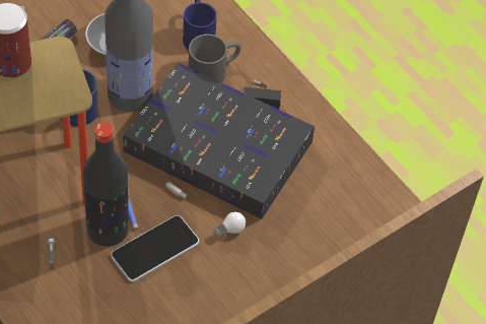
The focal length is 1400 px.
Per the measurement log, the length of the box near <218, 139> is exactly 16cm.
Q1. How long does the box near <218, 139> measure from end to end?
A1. 16cm.

